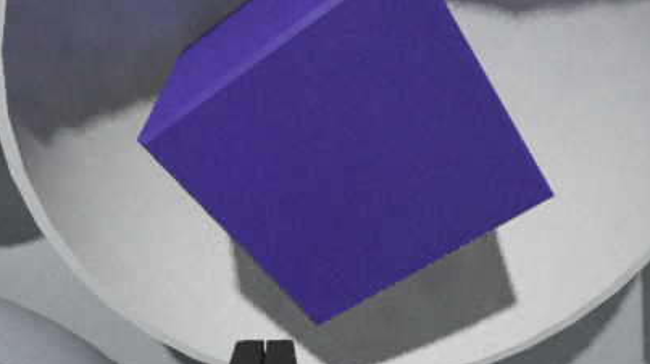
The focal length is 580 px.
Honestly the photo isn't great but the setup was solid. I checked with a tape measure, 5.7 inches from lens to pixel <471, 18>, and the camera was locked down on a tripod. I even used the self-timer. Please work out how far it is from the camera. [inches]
5.7 inches
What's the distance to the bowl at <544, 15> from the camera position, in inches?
5.6 inches
